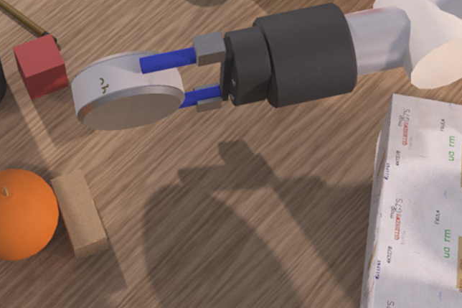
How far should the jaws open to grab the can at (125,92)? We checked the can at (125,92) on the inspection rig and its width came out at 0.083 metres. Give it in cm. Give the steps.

Physical span ≈ 8.3 cm (your figure)
There's nothing to calculate: the width is 8.3 cm.
